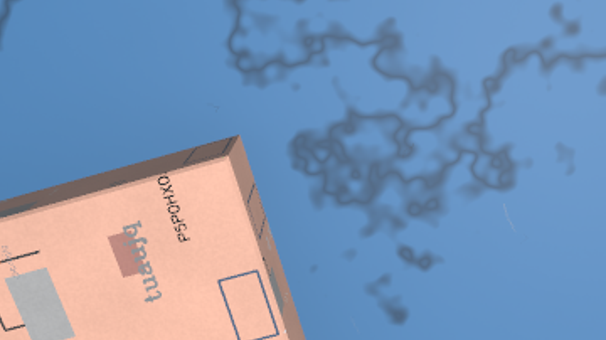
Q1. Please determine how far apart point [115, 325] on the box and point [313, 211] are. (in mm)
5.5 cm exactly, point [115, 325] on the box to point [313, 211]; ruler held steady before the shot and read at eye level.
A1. 55 mm.

